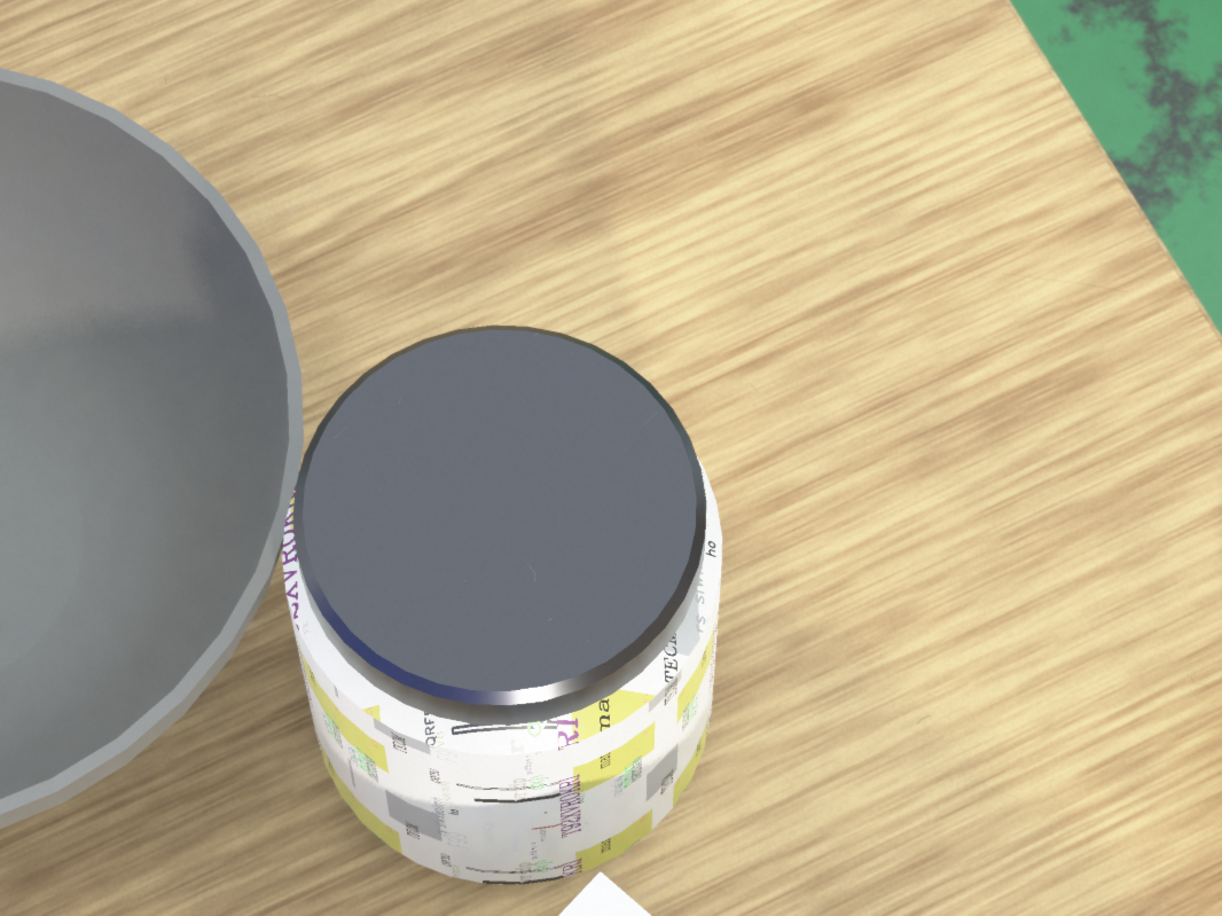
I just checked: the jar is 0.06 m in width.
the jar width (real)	0.06 m
